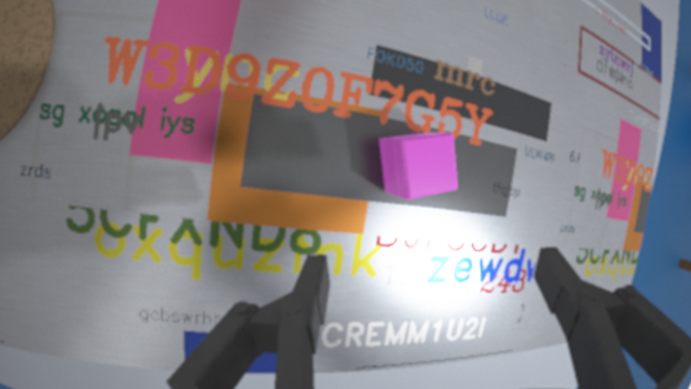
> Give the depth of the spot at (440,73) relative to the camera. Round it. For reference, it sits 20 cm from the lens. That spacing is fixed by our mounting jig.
20 cm
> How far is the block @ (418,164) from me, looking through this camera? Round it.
about 17 cm
